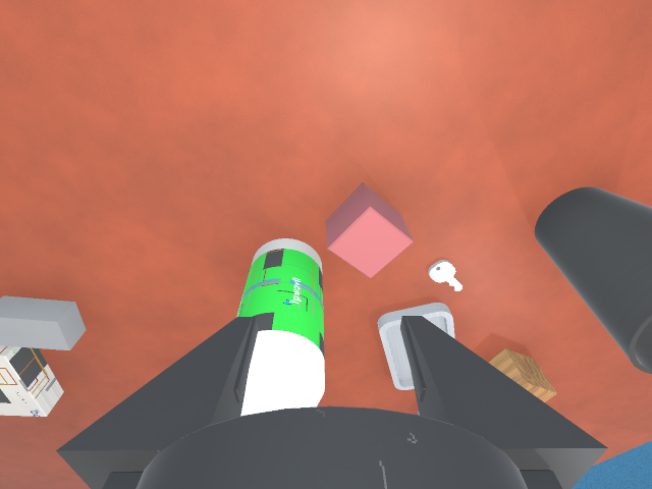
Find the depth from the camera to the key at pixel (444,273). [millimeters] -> about 277 millimetres
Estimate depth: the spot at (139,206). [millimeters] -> about 239 millimetres
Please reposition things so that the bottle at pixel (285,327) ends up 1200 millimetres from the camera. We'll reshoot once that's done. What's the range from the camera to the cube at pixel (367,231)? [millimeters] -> about 207 millimetres
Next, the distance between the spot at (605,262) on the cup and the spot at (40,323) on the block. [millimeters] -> about 420 millimetres
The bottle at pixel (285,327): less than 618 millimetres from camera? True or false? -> true
